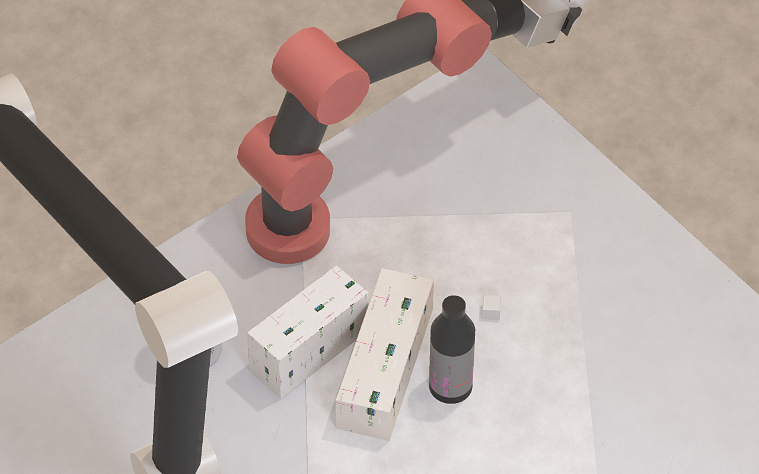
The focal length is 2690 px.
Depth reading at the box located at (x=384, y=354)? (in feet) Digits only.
11.5
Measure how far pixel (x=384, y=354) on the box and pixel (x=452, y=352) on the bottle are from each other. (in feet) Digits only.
0.3
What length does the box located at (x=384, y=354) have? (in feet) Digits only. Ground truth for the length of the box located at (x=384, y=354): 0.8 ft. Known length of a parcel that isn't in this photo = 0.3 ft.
0.8
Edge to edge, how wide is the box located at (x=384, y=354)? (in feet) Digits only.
0.3
